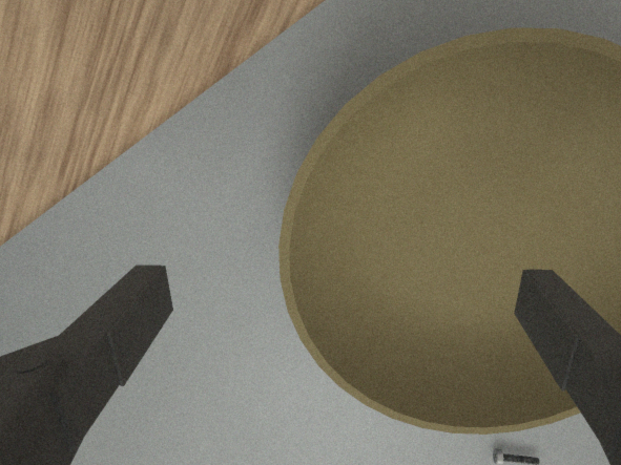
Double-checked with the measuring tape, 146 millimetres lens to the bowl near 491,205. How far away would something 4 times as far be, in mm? 584 mm.
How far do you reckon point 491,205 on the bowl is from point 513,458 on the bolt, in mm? ~123 mm.
